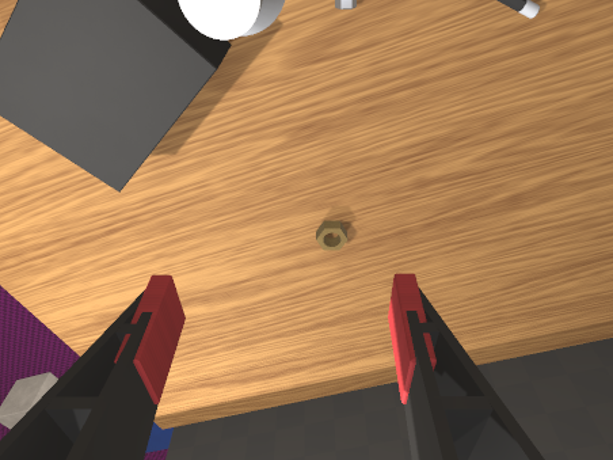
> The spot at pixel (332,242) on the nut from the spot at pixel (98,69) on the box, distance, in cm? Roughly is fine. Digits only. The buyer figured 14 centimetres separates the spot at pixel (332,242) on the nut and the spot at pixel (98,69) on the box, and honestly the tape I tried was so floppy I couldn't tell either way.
23
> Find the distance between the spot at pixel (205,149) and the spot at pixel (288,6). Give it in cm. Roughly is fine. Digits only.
13
